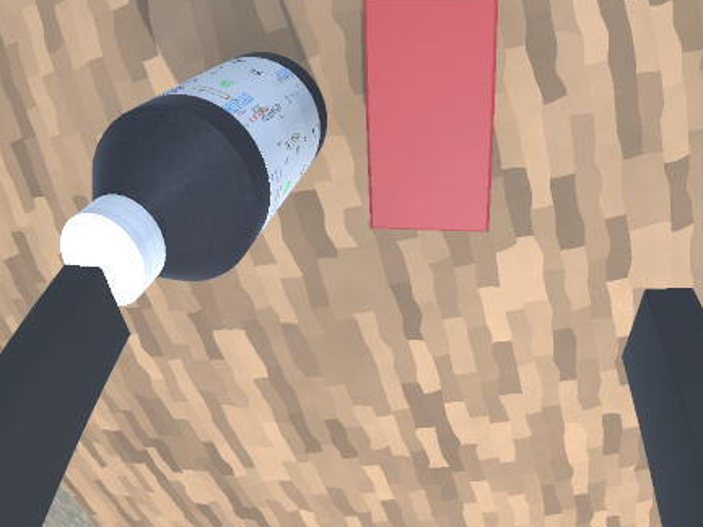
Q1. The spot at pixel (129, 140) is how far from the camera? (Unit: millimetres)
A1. About 174 millimeters.

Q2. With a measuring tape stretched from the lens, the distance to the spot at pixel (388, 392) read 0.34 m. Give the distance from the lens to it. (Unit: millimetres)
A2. 340 millimeters.

